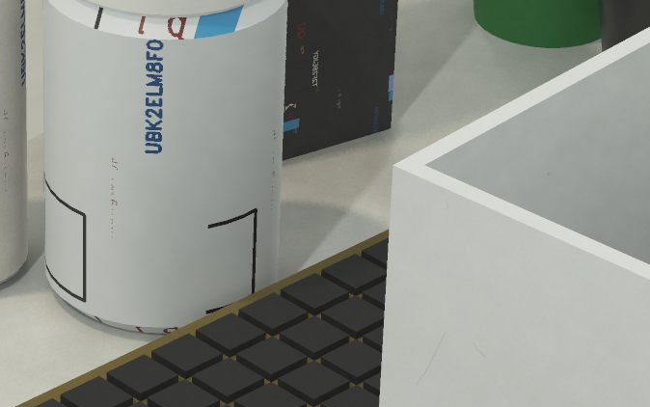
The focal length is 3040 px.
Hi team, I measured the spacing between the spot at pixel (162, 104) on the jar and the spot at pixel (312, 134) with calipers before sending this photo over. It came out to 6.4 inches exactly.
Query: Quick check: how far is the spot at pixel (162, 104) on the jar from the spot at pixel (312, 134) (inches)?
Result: 6.4
